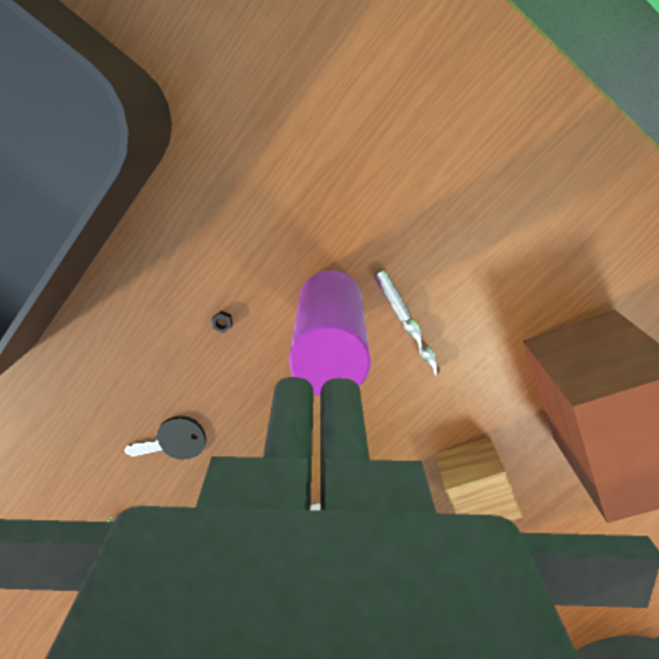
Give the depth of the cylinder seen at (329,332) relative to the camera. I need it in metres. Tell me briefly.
Close to 0.207 m.
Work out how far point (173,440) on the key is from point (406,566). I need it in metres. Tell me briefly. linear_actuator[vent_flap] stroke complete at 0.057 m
0.244 m or so.
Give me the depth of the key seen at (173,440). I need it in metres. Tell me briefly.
The camera is 0.309 m from the key seen at (173,440).
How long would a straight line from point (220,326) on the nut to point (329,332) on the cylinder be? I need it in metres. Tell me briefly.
Just about 0.093 m.
